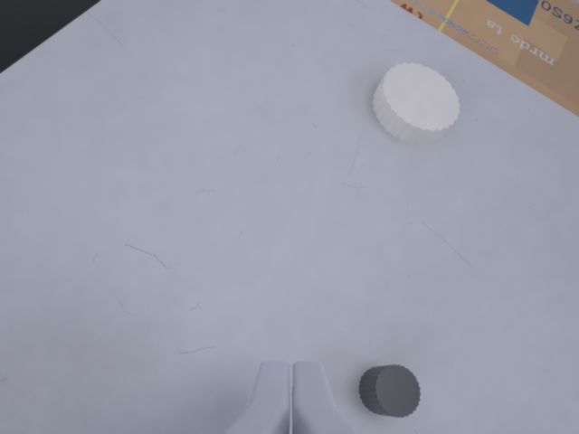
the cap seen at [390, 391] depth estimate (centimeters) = 14.2
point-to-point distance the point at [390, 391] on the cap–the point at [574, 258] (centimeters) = 13.4
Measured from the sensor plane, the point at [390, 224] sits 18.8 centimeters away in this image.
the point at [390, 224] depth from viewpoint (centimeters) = 18.8
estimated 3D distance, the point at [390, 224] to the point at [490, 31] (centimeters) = 17.5
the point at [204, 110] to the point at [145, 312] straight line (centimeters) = 9.7
